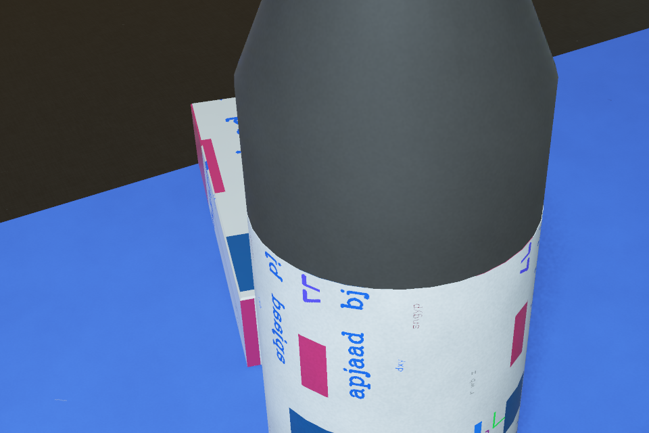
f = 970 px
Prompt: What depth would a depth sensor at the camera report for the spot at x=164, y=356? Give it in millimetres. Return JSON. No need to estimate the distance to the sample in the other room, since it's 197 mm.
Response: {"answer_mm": 421}

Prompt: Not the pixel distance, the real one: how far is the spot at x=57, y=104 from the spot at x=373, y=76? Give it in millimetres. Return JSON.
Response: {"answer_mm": 1921}

